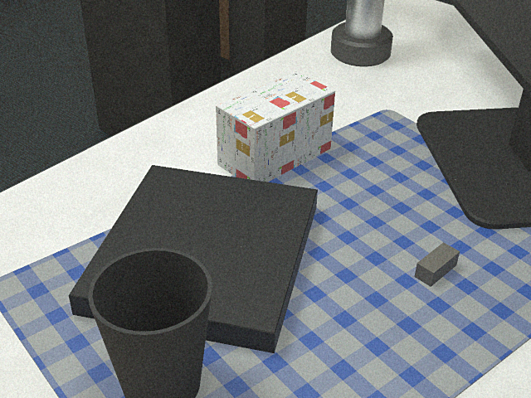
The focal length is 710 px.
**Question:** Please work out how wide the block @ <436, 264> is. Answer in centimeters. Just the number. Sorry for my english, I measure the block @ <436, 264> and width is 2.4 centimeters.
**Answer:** 2.4

